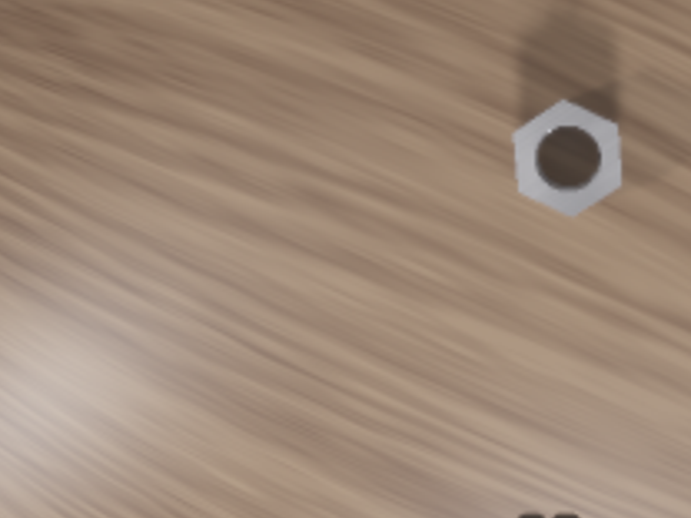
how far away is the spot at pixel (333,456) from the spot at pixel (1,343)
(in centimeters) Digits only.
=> 11.3
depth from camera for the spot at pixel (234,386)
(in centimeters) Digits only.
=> 16.5
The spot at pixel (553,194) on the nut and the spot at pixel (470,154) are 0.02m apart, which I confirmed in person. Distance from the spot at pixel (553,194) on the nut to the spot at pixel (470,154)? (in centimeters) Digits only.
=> 2
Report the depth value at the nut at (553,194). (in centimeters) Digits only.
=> 11.3
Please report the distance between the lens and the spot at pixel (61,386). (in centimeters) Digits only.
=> 17.5
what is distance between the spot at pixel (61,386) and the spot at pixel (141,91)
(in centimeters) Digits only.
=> 8.2
